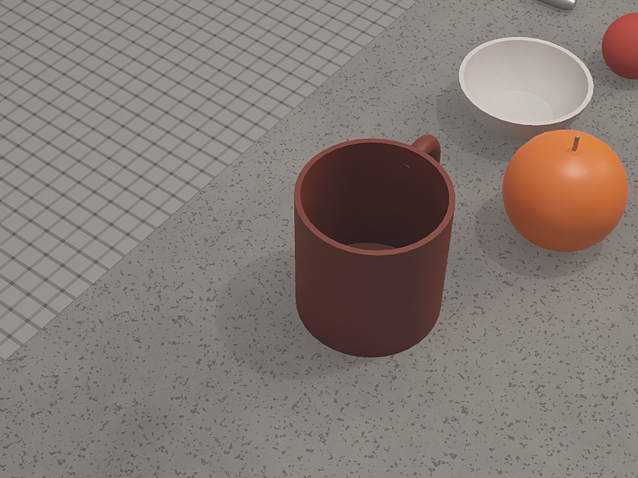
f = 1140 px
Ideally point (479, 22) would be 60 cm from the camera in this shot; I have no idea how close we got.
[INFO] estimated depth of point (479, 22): 78 cm.
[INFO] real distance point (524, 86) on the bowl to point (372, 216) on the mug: 17 cm.
